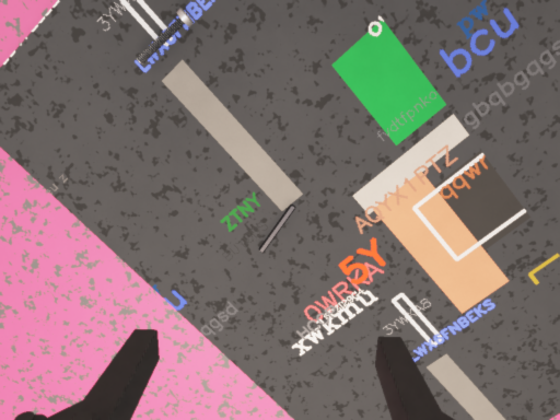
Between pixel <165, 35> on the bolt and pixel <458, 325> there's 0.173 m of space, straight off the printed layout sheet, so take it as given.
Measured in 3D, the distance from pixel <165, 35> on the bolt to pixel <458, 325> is 0.173 m.
